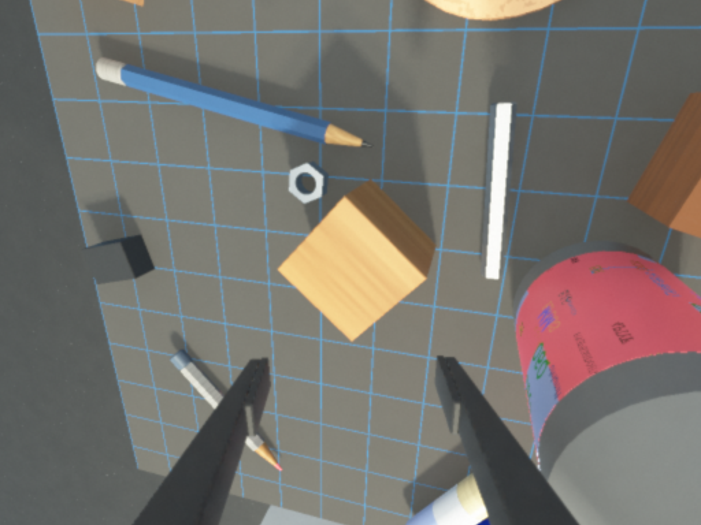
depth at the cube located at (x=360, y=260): 0.161 m.
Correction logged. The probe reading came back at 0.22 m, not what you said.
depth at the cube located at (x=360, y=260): 0.22 m.
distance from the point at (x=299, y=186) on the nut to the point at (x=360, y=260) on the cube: 0.081 m.
